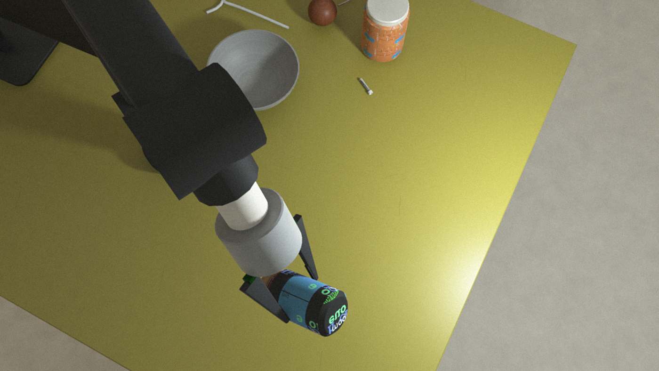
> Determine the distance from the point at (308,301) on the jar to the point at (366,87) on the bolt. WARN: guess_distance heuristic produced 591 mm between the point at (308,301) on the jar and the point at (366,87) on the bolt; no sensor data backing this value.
My estimate is 608 mm.
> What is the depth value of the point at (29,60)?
1239 mm or so.
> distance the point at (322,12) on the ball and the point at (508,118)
About 441 mm apart.
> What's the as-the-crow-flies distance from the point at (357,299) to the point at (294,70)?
Estimated: 470 mm.
